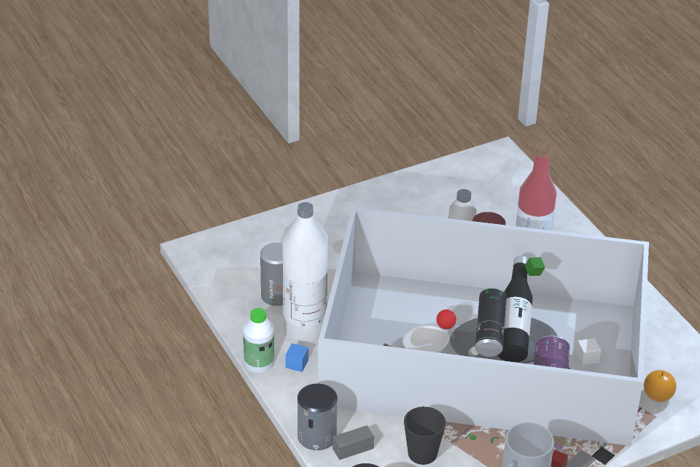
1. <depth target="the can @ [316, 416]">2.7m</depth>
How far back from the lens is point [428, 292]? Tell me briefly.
Along the camera's viewing axis, point [428, 292] is 3.05m out.
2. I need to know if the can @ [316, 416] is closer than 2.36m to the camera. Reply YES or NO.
NO.
